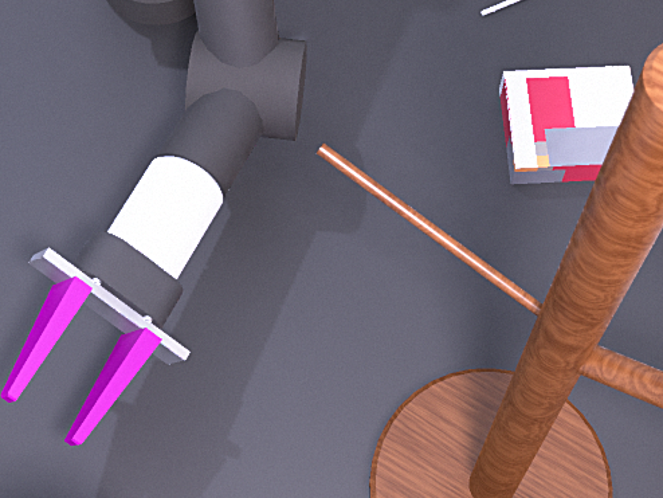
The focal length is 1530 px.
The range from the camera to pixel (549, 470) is 857 mm.
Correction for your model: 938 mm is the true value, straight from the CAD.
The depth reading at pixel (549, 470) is 938 mm.
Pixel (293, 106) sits 933 mm from the camera.
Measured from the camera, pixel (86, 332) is 981 mm away.
